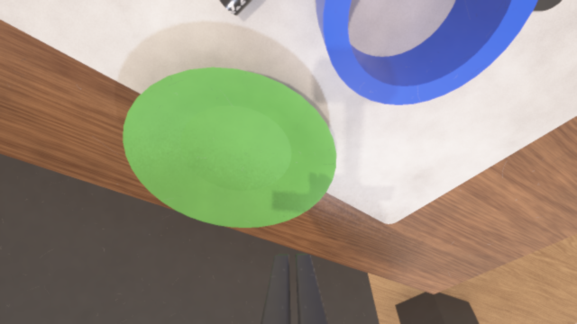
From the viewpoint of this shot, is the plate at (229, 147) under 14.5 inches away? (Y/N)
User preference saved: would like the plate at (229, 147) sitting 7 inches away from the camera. Y.
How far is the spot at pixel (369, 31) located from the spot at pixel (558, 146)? 8.6 inches.
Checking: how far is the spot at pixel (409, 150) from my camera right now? 9.6 inches.
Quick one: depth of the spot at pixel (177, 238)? 17.2 inches.
